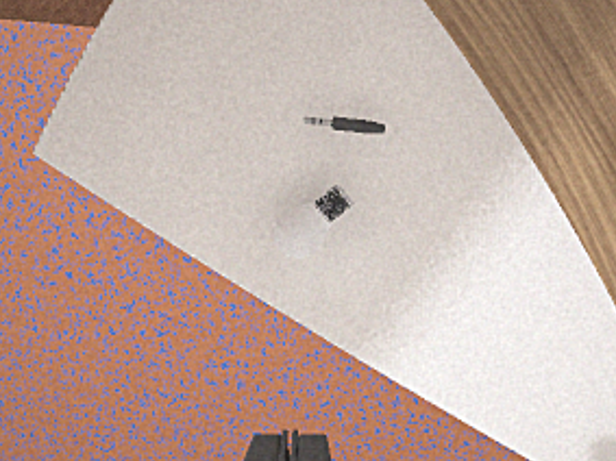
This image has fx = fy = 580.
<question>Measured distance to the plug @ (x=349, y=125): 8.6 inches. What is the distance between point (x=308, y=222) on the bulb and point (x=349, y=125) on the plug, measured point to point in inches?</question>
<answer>1.6 inches</answer>
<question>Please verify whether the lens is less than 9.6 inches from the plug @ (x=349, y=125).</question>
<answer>Yep</answer>
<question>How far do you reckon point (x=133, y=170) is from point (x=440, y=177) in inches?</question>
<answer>4.9 inches</answer>
